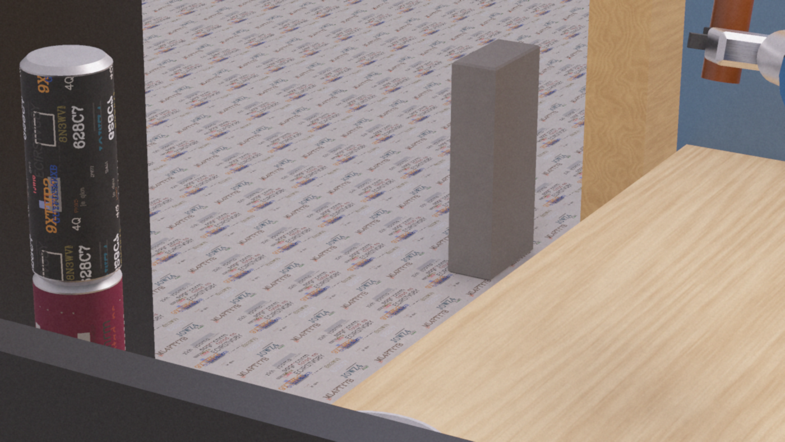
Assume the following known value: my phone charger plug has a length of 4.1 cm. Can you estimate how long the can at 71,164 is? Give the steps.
Distance from the camera ≈ 118.0 cm
Edges: (65, 45), (77, 286)
Size in the image = √((77 − 65)² + (286 − 45)²) = 241 px
Focal length ≈ 2030 px
True size = distance from the camera × size in the image ÷ focal length = 118.0 × 241 ÷ 2030 = 14.0 cm
